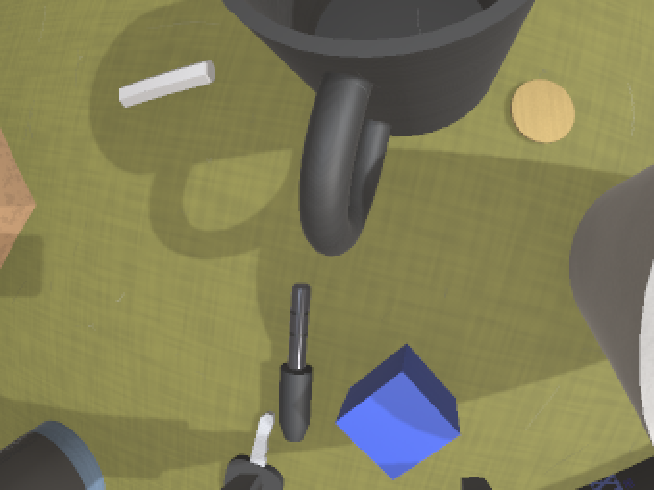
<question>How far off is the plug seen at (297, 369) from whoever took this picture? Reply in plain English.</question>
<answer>Relative to the camera, the plug seen at (297, 369) sits at a depth of 14.7 cm.</answer>
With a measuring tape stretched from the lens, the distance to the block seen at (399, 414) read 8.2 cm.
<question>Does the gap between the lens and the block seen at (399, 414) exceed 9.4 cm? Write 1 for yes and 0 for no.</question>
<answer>0</answer>
